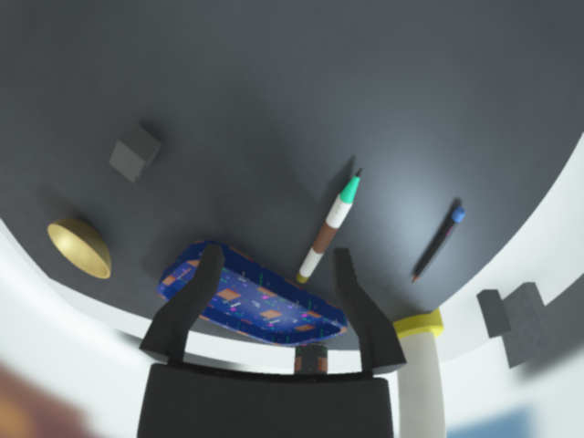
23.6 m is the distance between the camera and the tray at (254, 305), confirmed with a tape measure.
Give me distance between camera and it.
Roughly 23.6 cm. The 23.6 m figure must have the wrong number or unit.
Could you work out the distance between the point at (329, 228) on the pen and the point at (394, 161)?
5.3 cm
